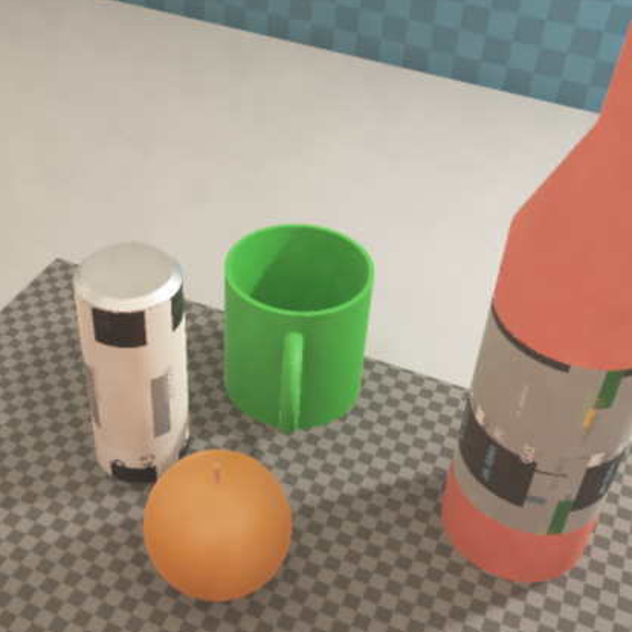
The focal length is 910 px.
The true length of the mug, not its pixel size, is 12 cm.
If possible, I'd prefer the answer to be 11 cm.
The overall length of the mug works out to 12 cm.
